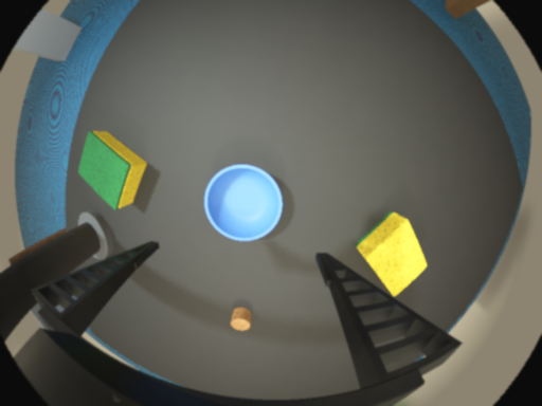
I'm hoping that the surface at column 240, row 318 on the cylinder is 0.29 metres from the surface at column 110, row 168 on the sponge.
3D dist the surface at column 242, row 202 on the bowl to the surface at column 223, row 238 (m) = 0.06
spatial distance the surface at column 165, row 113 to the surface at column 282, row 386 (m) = 0.69
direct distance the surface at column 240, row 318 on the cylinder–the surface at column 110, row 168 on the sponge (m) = 0.27
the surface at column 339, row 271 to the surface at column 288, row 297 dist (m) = 0.2
